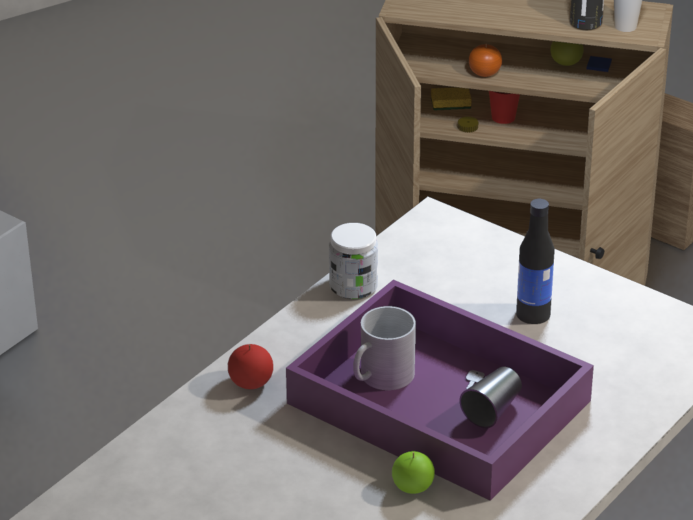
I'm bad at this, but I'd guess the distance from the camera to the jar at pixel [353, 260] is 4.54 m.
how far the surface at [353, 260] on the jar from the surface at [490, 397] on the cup Approx. 0.41 m.
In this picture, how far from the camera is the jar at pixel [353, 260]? Approx. 3.6 m.
